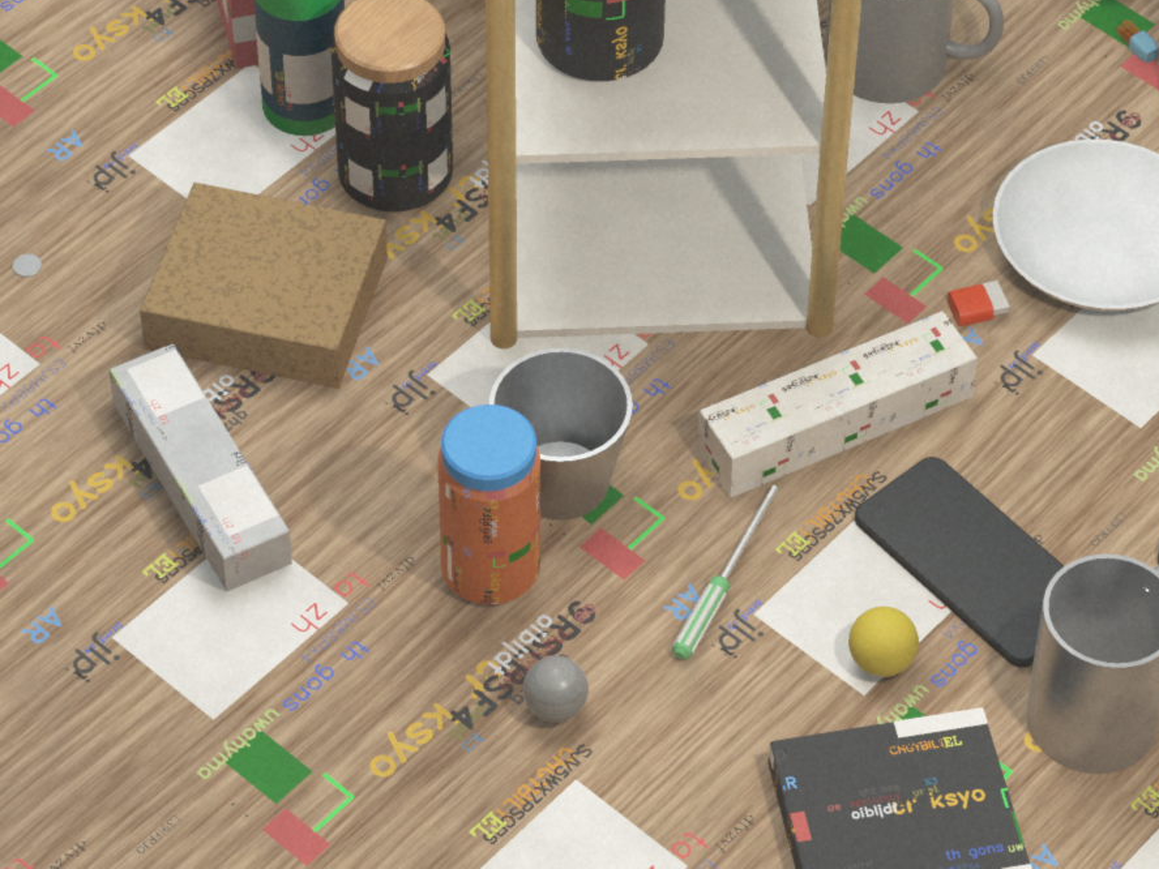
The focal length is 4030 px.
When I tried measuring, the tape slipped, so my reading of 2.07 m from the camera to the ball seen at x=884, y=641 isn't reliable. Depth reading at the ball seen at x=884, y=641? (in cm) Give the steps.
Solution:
Real size ≈ 4.2 cm
Opposite edges: (849, 641), (918, 641)
Size in the image = 918 − 849 = 69 px
Distance = focal length × real size / size in the image = 4030 × 4.2 / 69 = 245.3 cm
